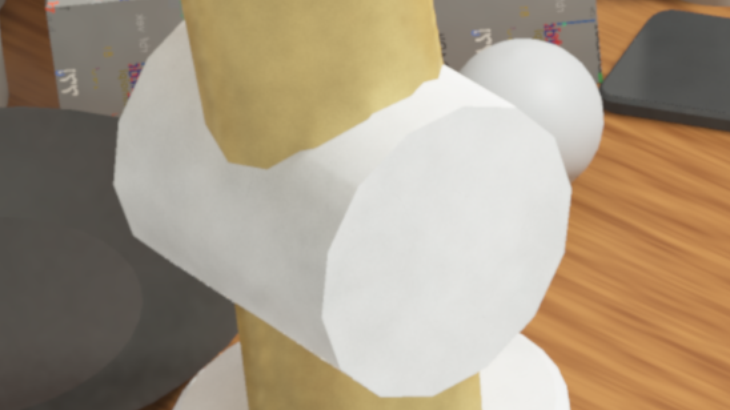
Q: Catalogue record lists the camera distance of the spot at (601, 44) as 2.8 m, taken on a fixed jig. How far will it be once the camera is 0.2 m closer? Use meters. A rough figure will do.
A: That comes to 2.6 m.
